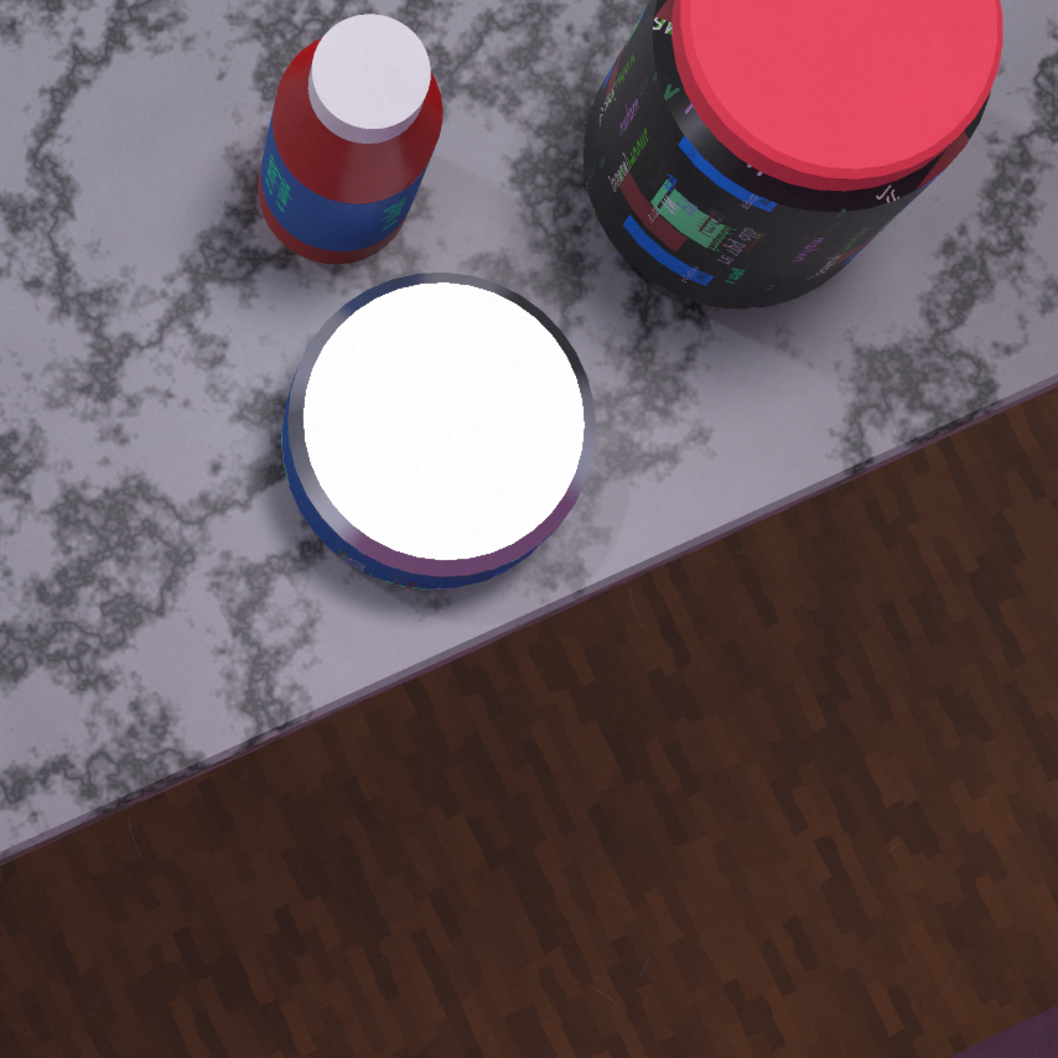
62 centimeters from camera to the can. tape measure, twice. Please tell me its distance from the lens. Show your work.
Distance from the camera = 62.0 cm, as given
No estimate is needed, so the answer is 62.0 cm.
